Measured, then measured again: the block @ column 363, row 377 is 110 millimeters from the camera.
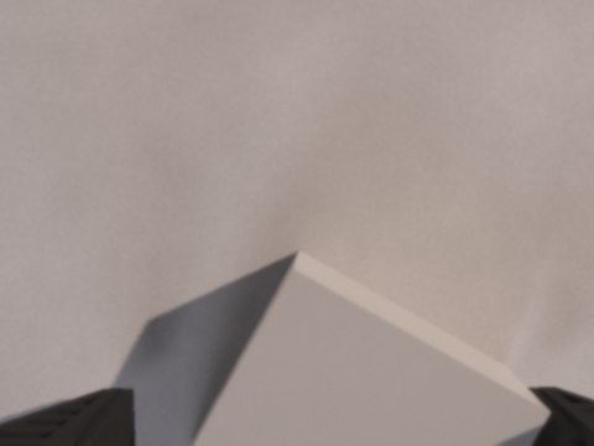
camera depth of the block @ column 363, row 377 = 110 millimeters
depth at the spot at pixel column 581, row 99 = 134 millimeters
